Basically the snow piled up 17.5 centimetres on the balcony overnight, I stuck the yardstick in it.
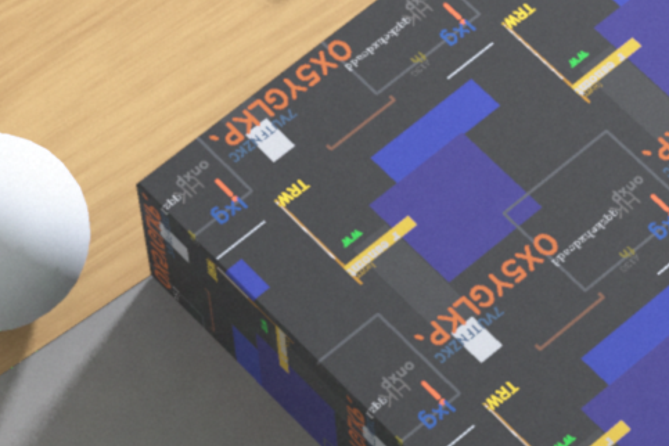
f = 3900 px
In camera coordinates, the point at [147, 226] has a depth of 112.3 centimetres.
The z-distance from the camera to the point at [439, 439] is 106.2 centimetres.
